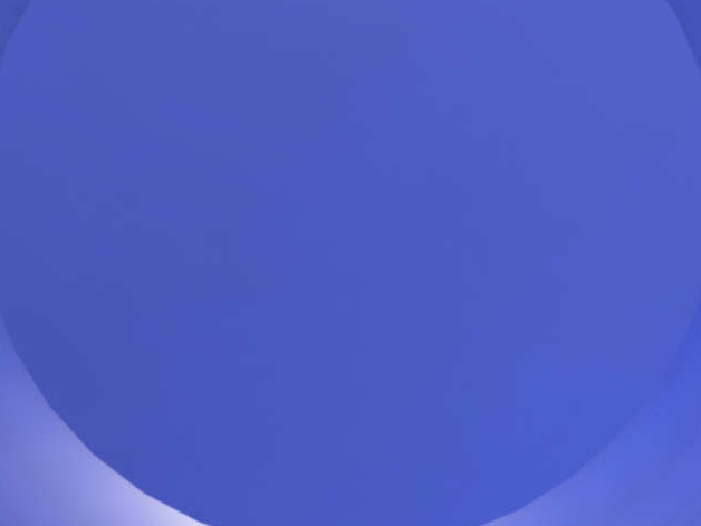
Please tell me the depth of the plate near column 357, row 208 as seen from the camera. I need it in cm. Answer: 70.2
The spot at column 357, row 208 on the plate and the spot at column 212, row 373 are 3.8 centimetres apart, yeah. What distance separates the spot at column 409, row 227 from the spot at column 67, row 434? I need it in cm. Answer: 6.9
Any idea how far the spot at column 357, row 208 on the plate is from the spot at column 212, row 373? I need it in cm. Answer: 3.8
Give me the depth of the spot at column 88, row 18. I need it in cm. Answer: 71.8
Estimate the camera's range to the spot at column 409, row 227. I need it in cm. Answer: 71
